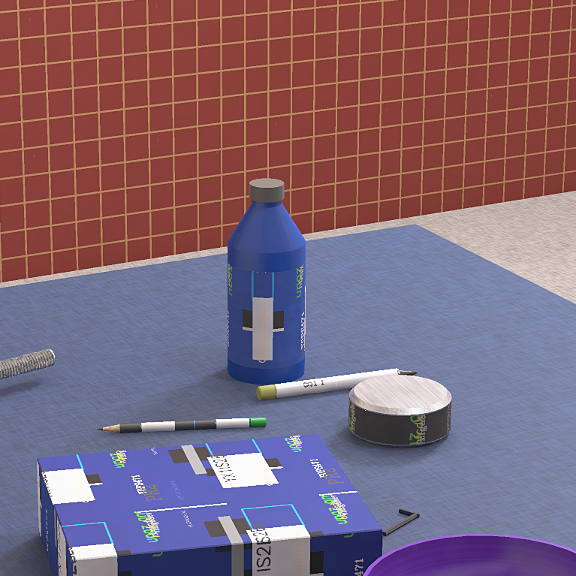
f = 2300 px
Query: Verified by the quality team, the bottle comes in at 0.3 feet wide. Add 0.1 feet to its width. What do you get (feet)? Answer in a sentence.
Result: It works out to 0.4 feet.
